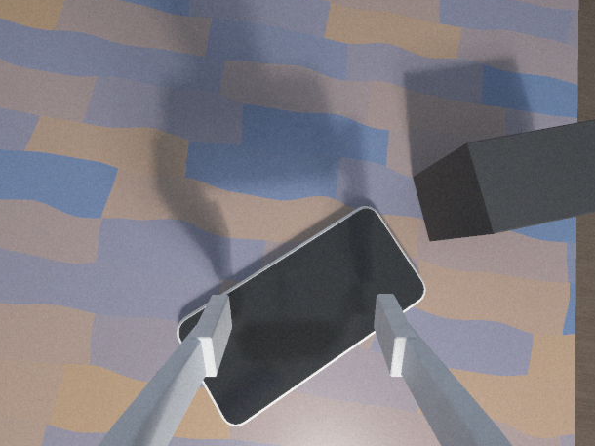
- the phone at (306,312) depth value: 19 cm
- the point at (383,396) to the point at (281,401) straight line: 7 cm
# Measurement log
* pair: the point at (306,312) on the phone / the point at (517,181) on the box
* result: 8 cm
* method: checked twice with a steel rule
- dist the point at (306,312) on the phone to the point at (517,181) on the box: 8 cm
